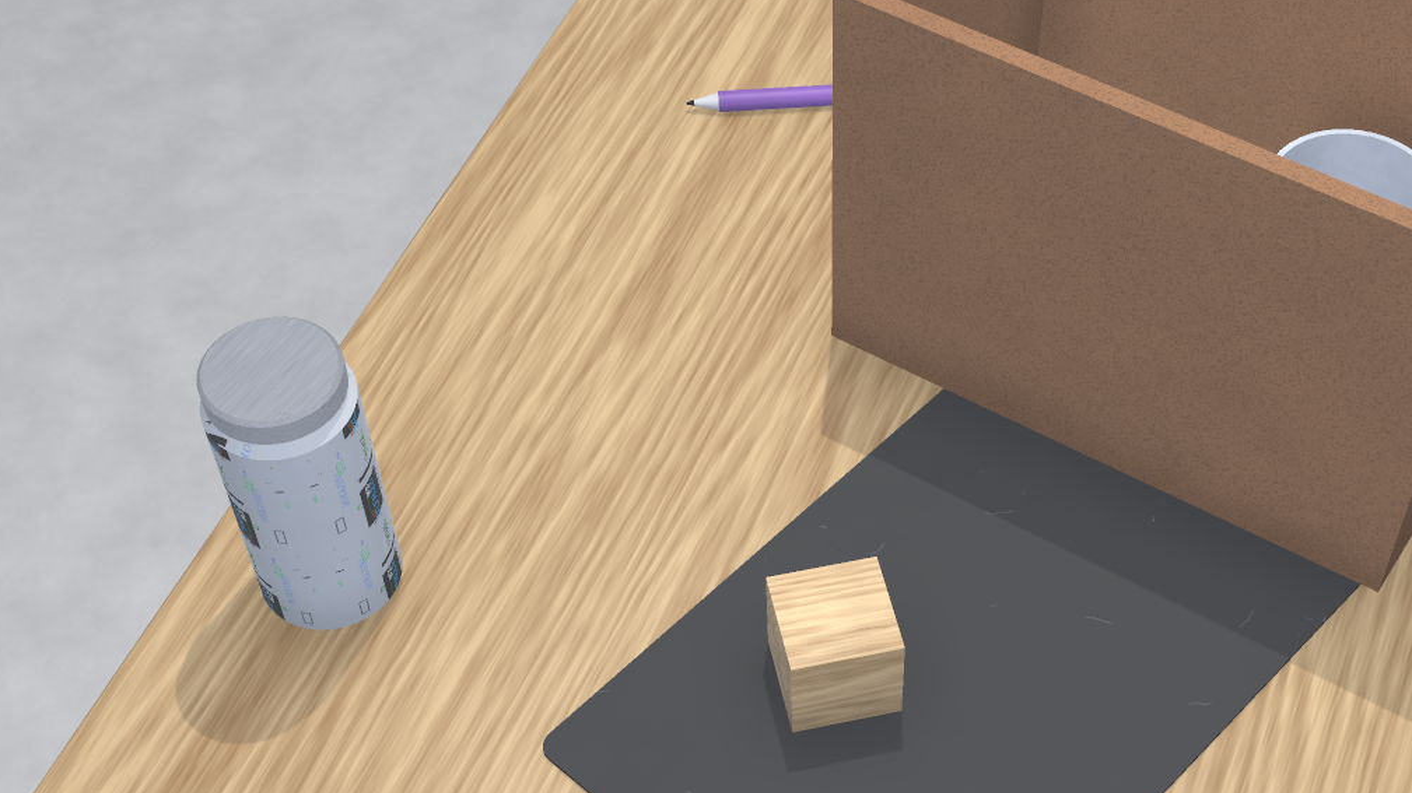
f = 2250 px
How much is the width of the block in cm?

6 centimeters

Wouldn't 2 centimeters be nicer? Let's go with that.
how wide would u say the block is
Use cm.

6 centimeters

